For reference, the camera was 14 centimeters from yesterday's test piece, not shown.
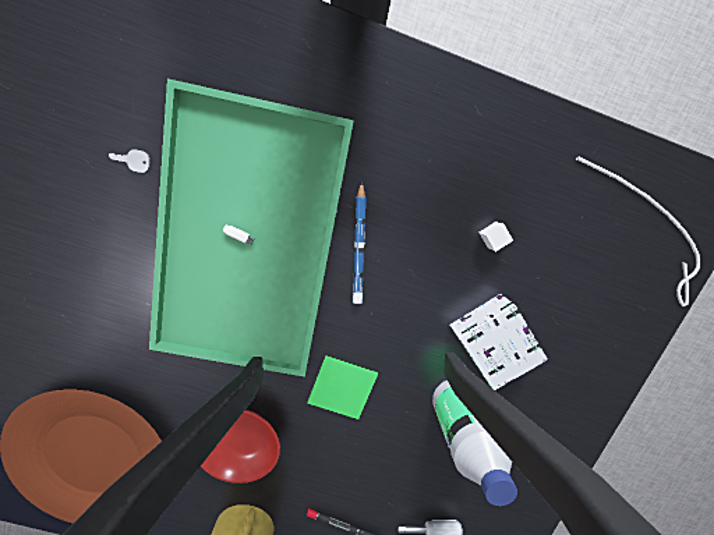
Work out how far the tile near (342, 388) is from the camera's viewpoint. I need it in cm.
45
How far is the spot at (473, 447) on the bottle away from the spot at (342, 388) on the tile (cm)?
18
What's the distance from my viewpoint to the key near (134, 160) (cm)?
38
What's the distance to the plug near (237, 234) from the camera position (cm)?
40
